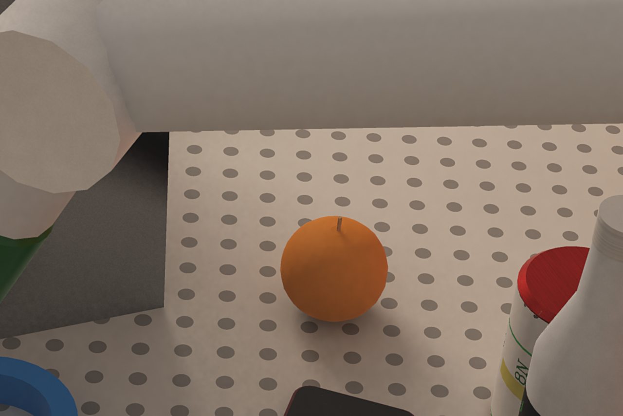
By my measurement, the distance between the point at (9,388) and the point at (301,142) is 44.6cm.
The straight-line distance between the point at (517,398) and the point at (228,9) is 60.5cm.
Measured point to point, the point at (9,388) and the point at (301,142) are 44.6cm apart.
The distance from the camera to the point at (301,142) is 159.3cm.
